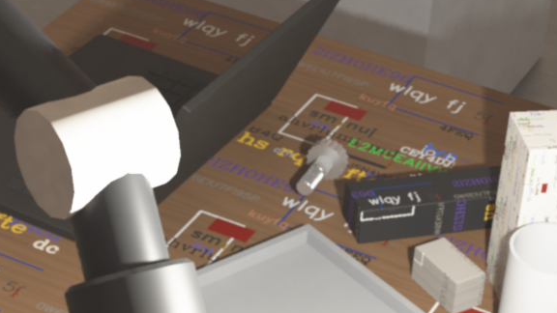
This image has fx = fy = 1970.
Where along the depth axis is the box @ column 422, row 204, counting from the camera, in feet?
5.9
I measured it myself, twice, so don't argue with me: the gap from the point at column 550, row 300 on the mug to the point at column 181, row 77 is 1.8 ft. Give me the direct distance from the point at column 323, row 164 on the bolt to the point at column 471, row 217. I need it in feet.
0.5
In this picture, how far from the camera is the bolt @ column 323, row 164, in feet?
6.2
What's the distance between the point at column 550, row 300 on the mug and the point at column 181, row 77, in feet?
1.8
